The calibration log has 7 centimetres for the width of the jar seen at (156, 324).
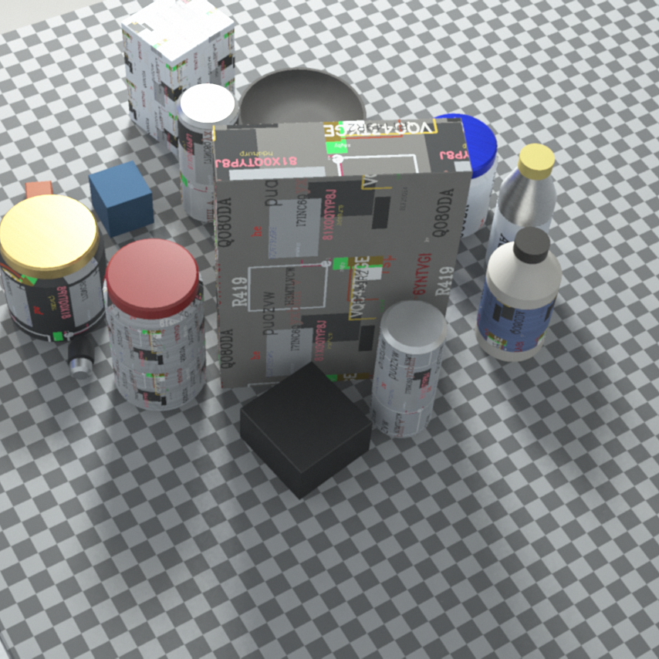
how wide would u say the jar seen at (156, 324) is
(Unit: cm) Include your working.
Real span ≈ 7.0 cm (your figure)
Answer: 7.0 cm
